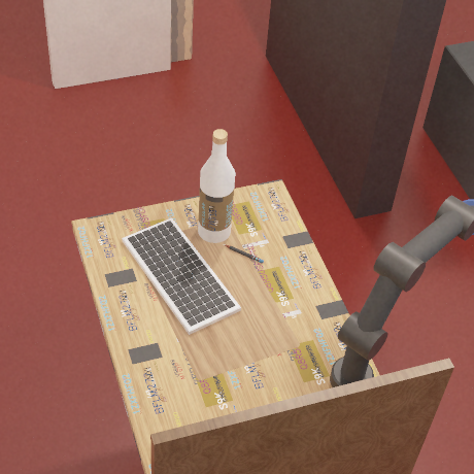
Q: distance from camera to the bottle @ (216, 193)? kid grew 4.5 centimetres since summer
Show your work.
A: Actual size ≈ 7.1 cm
Endpoints: (200, 185), (233, 186)
Size in pixels = √((233 - 200)² + (186 - 185)²) = 33 px
Focal length ≈ 970 px
Distance = focal length · actual size / size in pixels = 970 · 7.1 / 33 = 208.7 cm
